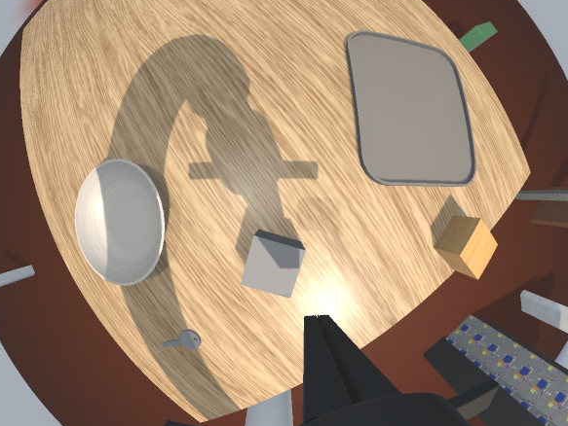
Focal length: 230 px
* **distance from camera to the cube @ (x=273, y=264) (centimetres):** 19.5
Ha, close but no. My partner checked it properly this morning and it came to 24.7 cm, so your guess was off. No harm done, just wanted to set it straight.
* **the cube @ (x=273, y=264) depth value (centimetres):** 24.7
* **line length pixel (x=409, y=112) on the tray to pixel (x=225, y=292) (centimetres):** 38.1
